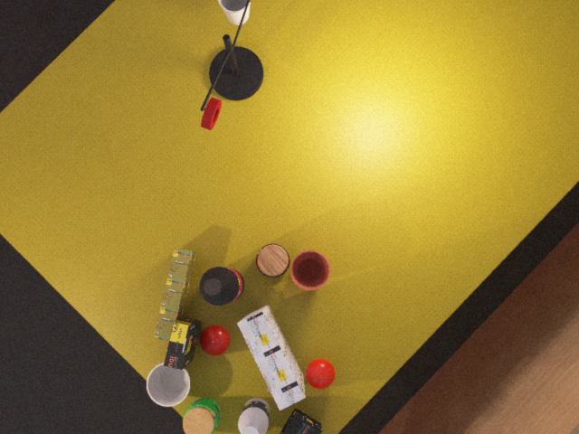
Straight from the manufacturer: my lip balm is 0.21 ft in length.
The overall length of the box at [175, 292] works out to 0.6 ft.
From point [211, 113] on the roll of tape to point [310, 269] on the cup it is 1.4 ft.
